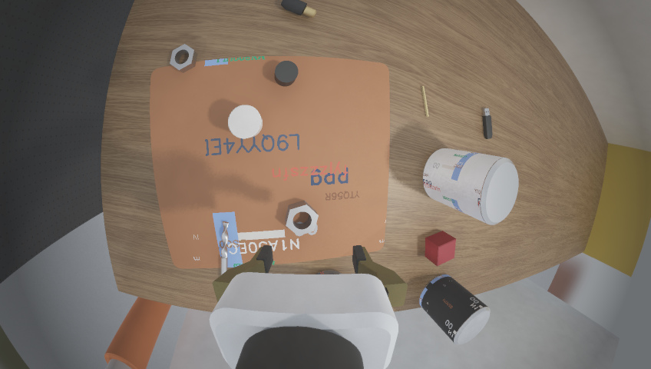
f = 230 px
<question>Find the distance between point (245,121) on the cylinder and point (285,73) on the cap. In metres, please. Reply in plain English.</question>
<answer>Straight-line distance, point (245,121) on the cylinder to point (285,73) on the cap: 0.065 m.</answer>
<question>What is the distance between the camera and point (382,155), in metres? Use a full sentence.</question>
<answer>Relative to the camera, point (382,155) sits at a depth of 0.273 m.</answer>
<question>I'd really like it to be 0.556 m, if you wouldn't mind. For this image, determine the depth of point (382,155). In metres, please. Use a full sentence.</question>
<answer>Along the camera's viewing axis, point (382,155) is 0.273 m out.</answer>
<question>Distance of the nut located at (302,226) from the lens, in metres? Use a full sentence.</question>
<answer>Relative to the camera, the nut located at (302,226) sits at a depth of 0.259 m.</answer>
